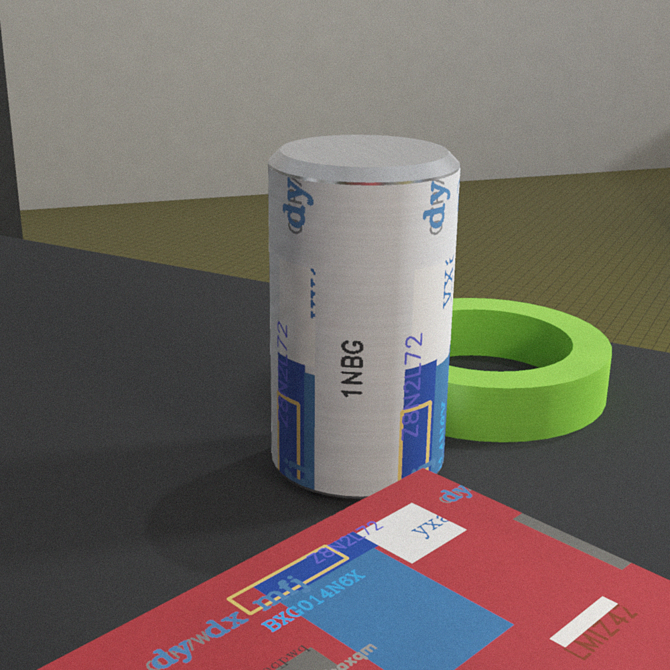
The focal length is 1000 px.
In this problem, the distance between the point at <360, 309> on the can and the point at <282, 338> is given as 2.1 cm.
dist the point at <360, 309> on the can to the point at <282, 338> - 2.1 cm.
